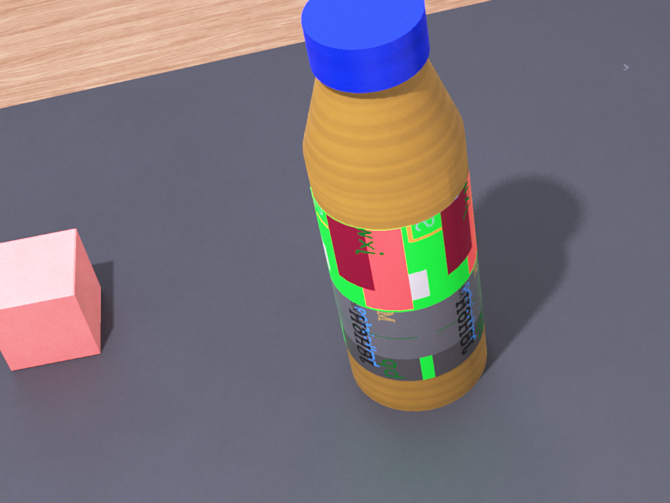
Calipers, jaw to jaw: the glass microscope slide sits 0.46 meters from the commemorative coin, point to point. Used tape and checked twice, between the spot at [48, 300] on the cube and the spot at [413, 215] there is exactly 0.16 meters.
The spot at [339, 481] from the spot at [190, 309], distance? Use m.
0.106
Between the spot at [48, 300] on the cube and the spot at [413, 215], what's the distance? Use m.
0.16
